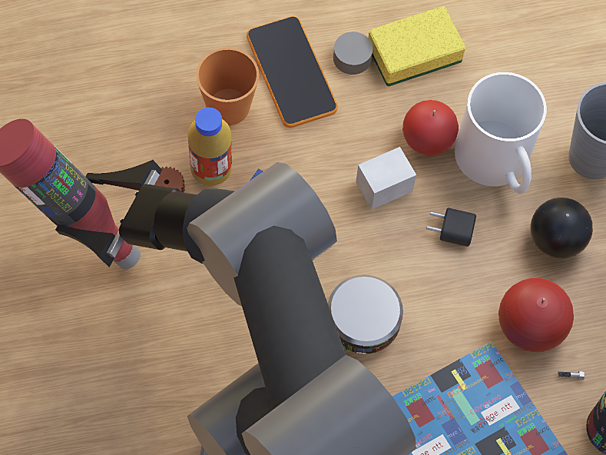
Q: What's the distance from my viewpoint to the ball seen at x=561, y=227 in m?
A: 1.608 meters.
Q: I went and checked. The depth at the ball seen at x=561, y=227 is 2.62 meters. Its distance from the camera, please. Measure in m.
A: 2.62 meters.
